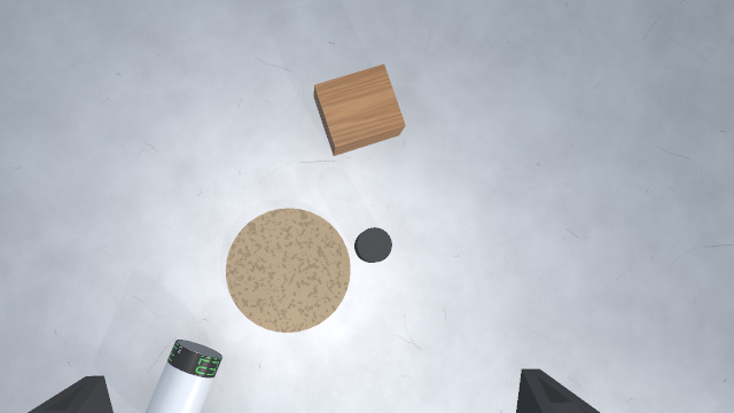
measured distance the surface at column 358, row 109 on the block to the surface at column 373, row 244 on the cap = 3.7 in.
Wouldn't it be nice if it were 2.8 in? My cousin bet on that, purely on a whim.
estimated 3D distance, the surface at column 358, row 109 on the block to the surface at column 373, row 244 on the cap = 3.7 in.
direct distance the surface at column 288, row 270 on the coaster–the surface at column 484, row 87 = 8 in.
